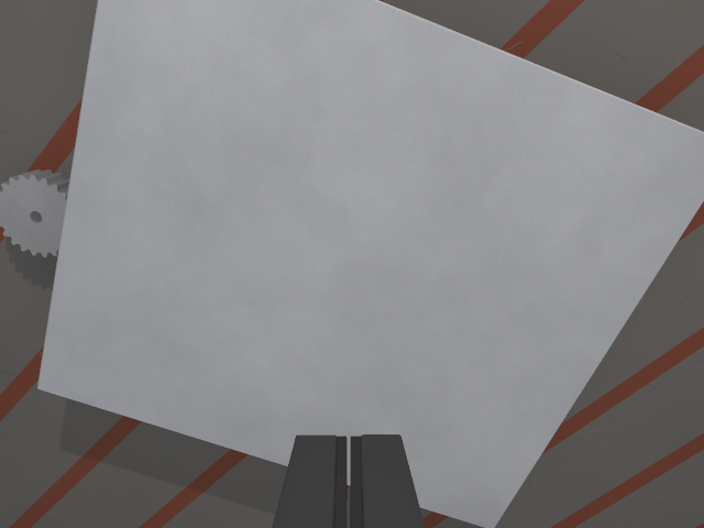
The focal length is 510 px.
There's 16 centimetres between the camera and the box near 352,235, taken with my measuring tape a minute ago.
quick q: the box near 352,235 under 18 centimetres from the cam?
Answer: Yes.
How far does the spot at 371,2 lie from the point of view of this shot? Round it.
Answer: 14 centimetres.
